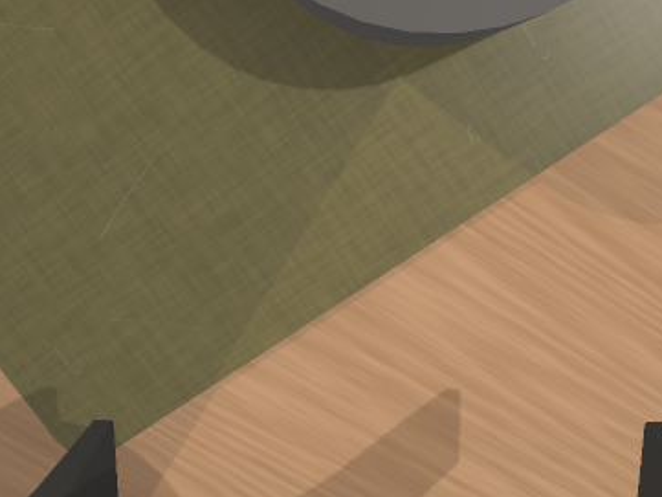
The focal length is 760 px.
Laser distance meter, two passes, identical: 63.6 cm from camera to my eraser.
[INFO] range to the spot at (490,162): 20.2 cm
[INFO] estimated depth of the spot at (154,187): 20.7 cm
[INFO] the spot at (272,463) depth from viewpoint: 22.4 cm
